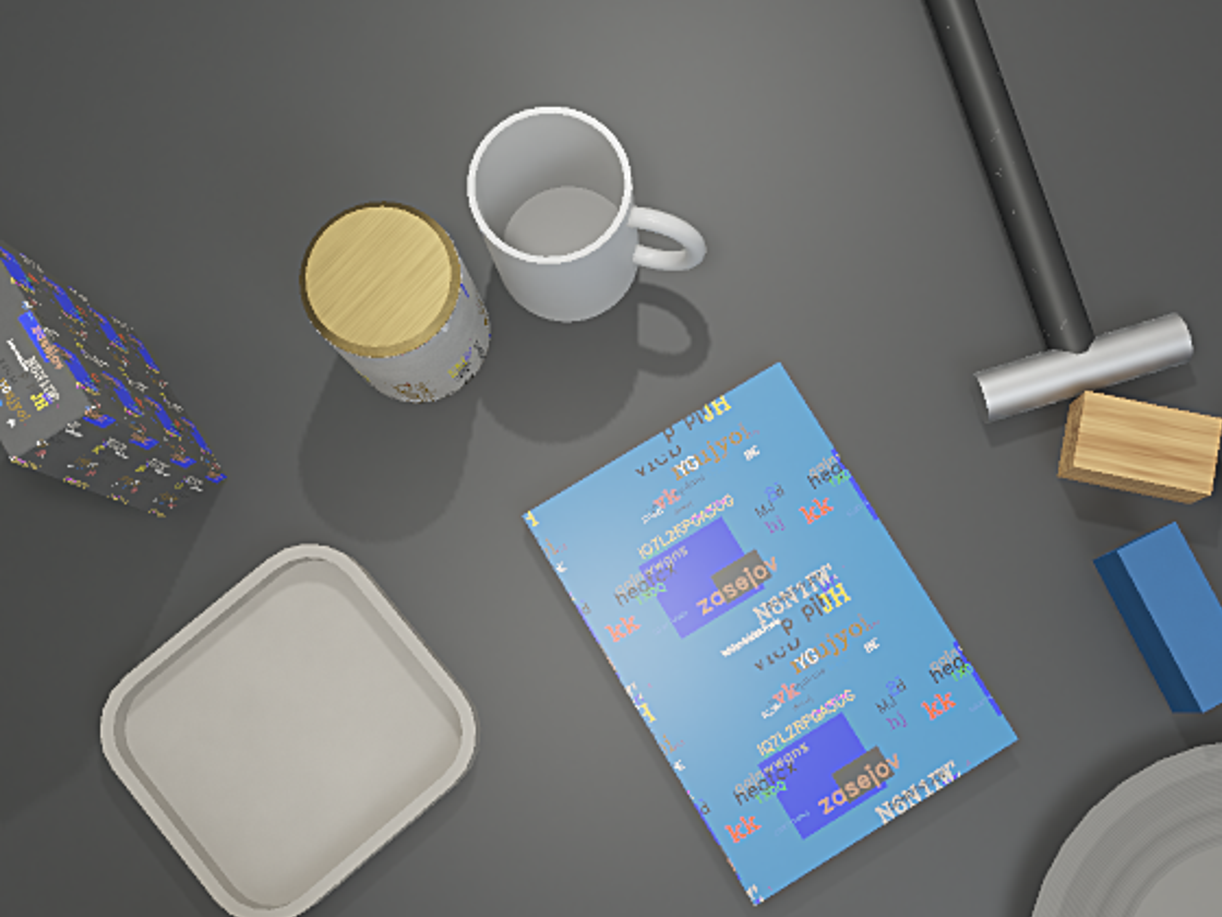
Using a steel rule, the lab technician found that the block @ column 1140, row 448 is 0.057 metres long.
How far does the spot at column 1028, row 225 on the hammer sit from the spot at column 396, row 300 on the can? I get 0.254 metres.
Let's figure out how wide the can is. 0.055 metres wide.
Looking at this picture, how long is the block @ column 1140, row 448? 0.057 metres.
